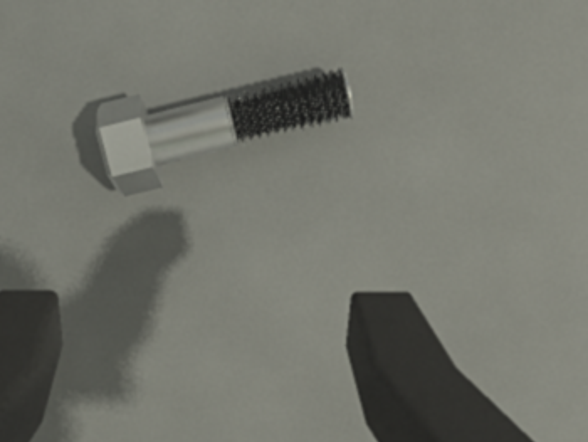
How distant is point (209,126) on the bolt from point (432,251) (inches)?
Around 2.5 inches.
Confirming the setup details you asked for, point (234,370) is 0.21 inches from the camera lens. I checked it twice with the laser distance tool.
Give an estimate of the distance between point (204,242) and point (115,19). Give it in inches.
Around 2.2 inches.
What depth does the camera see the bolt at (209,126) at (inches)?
Around 7.1 inches.
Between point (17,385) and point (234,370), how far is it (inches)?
Around 4.3 inches.
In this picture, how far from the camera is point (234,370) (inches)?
0.21 inches can't be right. It looks like about 8 inches.
